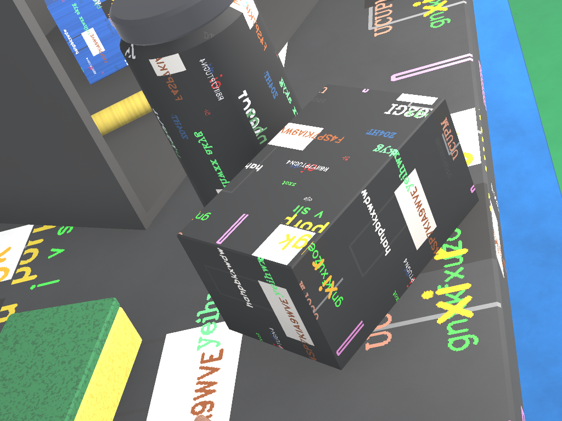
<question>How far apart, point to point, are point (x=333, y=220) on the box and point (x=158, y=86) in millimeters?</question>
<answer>126 mm</answer>
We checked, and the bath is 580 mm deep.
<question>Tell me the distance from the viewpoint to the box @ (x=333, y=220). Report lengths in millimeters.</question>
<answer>468 mm</answer>
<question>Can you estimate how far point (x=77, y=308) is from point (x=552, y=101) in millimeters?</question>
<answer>1782 mm</answer>
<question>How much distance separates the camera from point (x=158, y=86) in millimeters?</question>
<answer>533 mm</answer>
